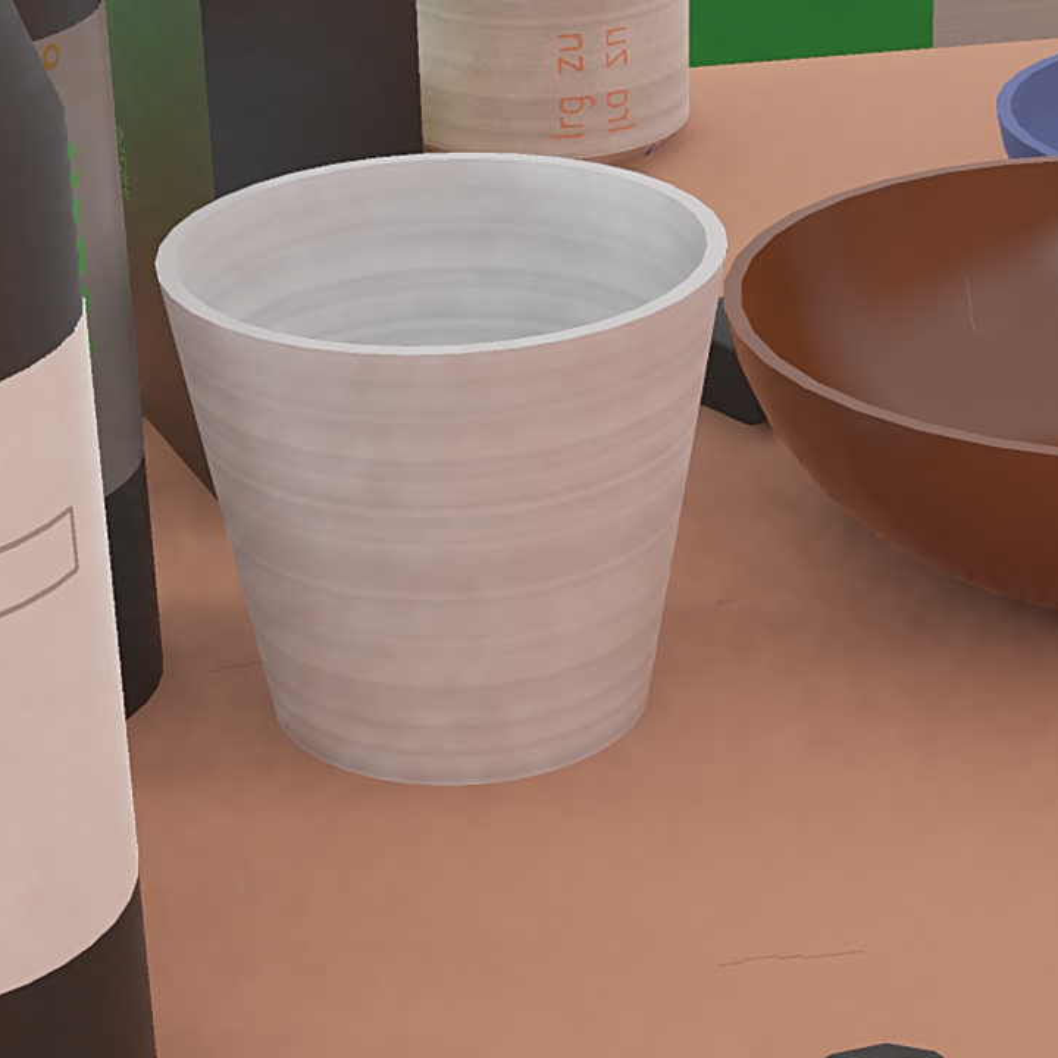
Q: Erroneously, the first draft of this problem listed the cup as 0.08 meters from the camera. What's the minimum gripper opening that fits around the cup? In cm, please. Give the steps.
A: Distance from the camera ~ 48.4 cm
Opposite edges: (225, 525), (700, 397)
Apparent size = sqrt((700 - 225)**2 + (525 - 397)**2) = 492 px
Focal length ~ 3180 px
True size = distance from the camera * apparent size / focal length = 48.4 * 492 / 3180 = 7.5 cm
